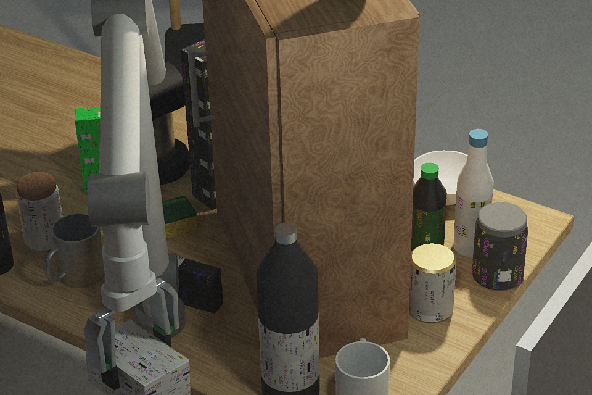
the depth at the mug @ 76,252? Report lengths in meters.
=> 2.28 metres
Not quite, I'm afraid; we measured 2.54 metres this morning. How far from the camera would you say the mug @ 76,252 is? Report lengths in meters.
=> 2.54 metres
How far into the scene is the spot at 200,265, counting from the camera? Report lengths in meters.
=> 2.5 metres
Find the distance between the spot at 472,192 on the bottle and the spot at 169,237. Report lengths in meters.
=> 0.59 metres
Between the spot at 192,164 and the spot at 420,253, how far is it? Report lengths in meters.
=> 0.55 metres
